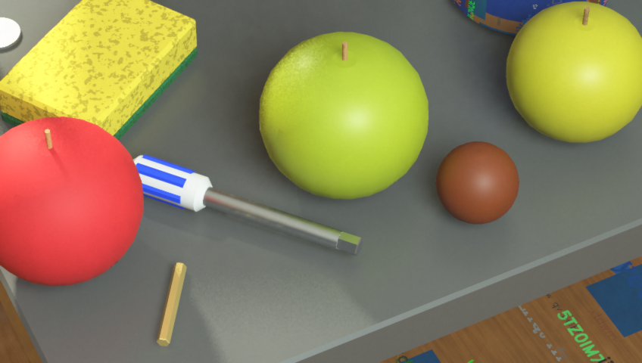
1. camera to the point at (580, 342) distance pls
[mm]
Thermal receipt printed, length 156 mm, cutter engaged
Approximately 1757 mm.
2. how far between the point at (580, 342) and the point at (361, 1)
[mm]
792 mm or so.
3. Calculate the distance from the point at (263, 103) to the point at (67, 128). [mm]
Straight line: 97 mm.
